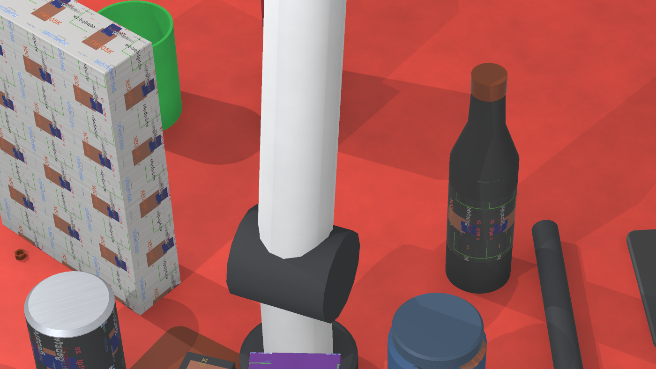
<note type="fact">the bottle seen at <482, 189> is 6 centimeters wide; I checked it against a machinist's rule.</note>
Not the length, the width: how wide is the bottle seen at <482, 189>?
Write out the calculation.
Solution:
Actual size = 6.0 cm (as stated)
Answer: 6.0 cm
